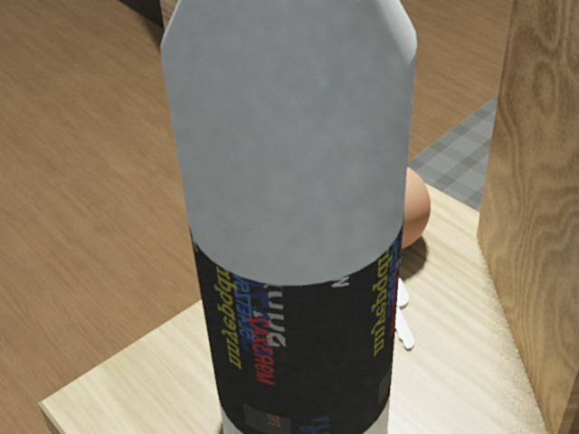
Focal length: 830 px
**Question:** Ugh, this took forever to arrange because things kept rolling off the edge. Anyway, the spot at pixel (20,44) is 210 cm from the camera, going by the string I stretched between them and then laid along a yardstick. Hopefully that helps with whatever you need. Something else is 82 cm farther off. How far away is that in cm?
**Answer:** 292 cm.

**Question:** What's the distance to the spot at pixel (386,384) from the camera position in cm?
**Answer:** ~38.5 cm.

